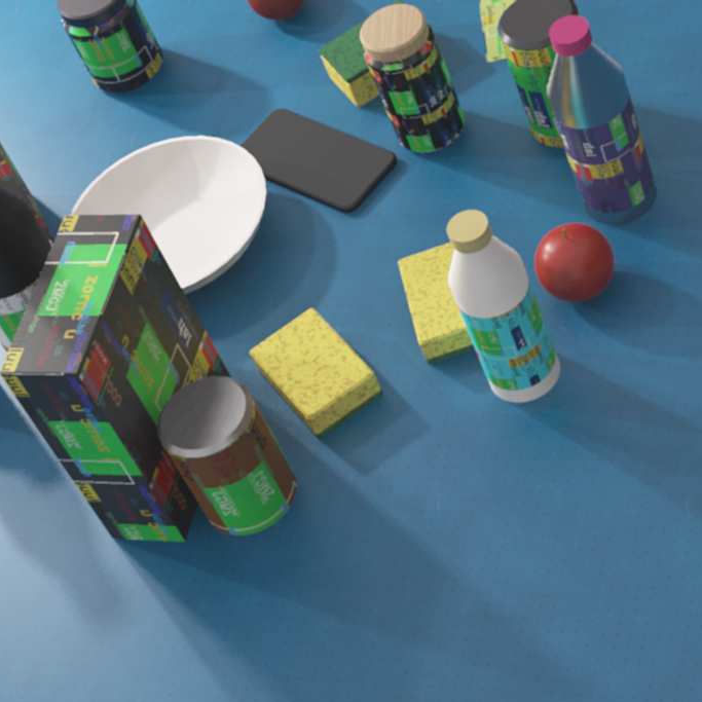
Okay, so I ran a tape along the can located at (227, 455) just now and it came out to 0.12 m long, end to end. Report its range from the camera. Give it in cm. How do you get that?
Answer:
Actual size ≈ 12.0 cm, as given
Endpoints: (187, 384), (266, 527)
Size in pixels = √((266 − 187)² + (527 − 384)²) = 163 px
Focal length ≈ 2190 px
Depth = focal length × actual size / size in pixels = 2190 × 12.0 / 163 = 161.2 cm
